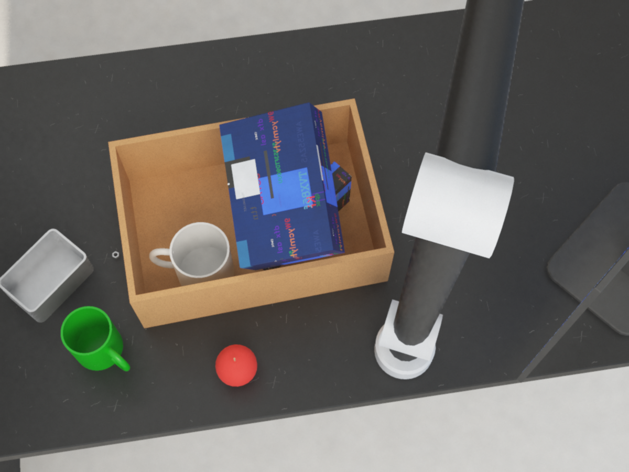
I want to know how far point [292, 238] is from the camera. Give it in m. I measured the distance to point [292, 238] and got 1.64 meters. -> 1.64 meters.
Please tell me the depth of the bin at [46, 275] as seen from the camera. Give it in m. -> 1.84 meters from the camera.
